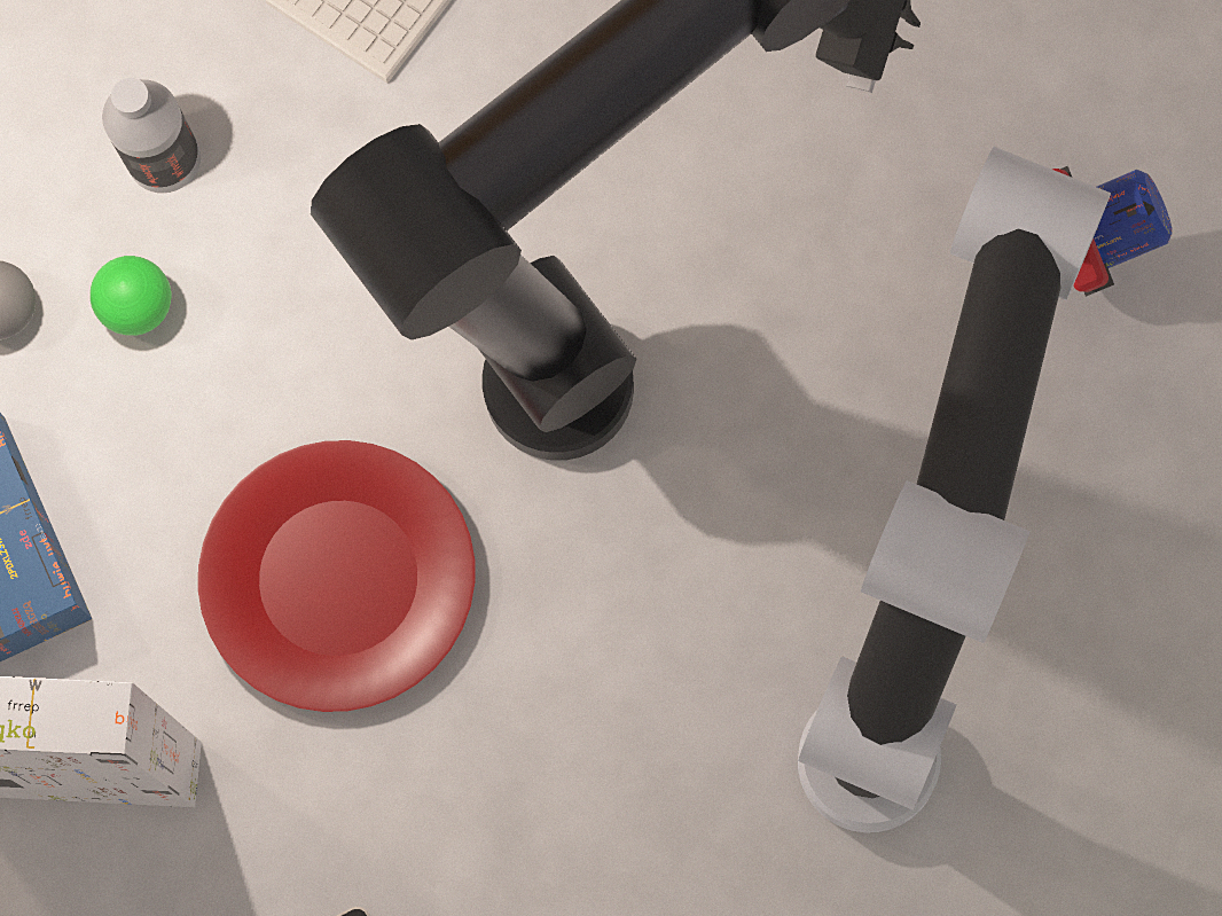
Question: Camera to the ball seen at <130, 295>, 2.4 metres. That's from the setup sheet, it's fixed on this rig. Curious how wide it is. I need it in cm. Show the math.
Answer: Depth = 240.0 cm (as stated)
Edge pixels: (91, 291), (170, 299)
Apparent size = √((170 - 91)² + (299 - 291)²) = 79 px
Focal length ≈ 2910 px
Physical size = depth · apparent size / focal length = 240.0 · 79 / 2910 = 6.5 cm
